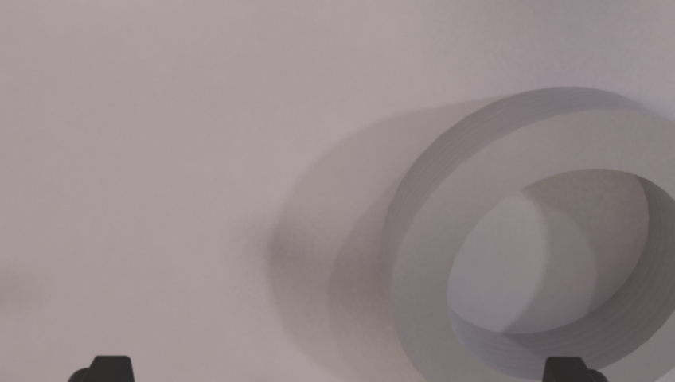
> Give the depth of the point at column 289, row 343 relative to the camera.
~8.1 in
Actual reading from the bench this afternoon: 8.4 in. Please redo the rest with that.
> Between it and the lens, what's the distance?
8.4 in
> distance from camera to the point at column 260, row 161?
~7.2 in
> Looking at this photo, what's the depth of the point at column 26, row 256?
~7.5 in
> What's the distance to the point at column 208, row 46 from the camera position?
~6.6 in
